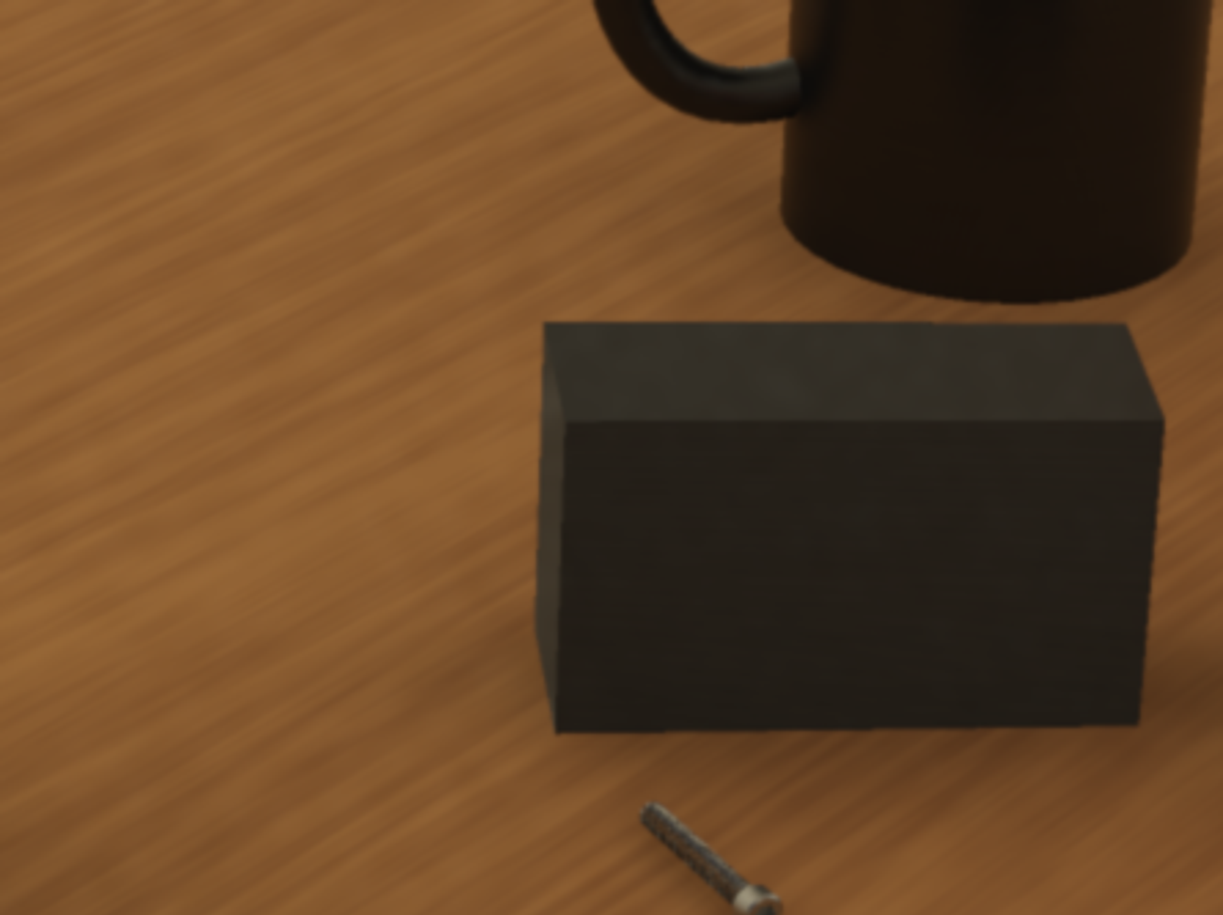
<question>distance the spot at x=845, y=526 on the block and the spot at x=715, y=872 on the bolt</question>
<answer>2.4in</answer>
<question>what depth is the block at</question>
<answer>33.9in</answer>
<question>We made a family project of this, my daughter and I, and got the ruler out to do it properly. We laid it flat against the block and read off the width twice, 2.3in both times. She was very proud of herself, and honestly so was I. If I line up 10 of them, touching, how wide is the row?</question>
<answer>23in</answer>
